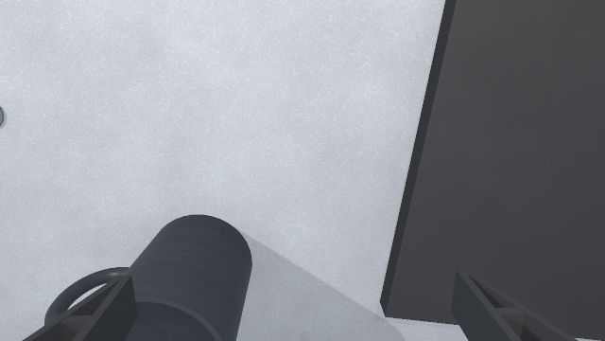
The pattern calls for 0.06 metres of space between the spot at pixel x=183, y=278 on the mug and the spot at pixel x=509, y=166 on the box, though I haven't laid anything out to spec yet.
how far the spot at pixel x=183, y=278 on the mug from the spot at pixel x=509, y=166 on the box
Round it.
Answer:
0.22 metres
